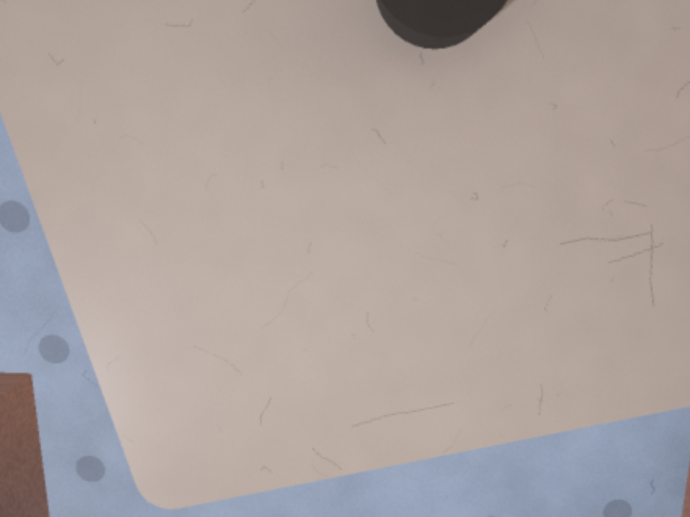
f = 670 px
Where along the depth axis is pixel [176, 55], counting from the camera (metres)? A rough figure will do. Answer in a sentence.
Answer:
The camera depth at pixel [176, 55] is 0.21 m.
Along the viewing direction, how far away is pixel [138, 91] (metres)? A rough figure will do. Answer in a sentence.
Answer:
The camera is separated from pixel [138, 91] by 0.22 m.
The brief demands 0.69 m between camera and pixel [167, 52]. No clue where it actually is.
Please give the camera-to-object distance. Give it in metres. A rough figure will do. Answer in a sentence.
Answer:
The camera depth at pixel [167, 52] is 0.21 m.
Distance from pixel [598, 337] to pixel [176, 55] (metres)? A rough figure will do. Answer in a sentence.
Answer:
The direct distance between pixel [176, 55] and pixel [598, 337] works out to 0.16 m.
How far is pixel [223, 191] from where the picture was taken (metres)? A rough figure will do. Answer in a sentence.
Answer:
The depth of pixel [223, 191] is 0.22 m.
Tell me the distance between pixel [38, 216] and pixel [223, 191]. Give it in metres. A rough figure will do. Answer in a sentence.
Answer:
The distance from pixel [38, 216] to pixel [223, 191] is 0.06 m.
